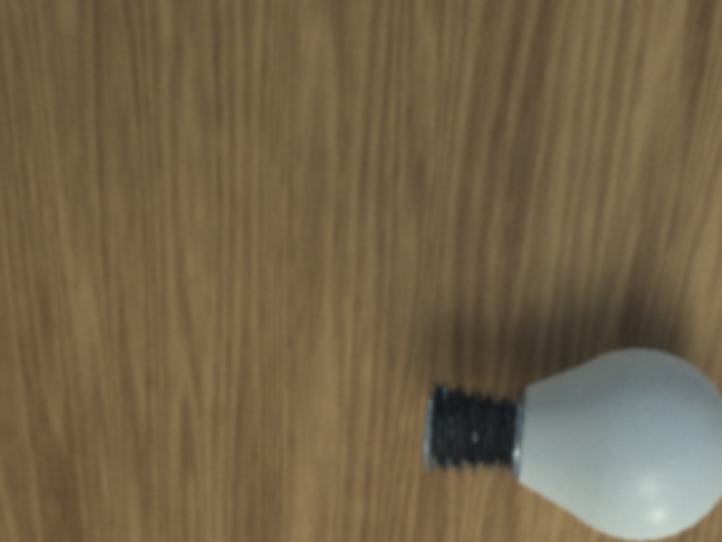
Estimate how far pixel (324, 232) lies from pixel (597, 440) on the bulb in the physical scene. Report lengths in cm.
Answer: Approximately 9.7cm
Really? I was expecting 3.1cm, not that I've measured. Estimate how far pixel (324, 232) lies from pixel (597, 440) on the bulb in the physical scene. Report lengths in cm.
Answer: Approximately 9.7cm
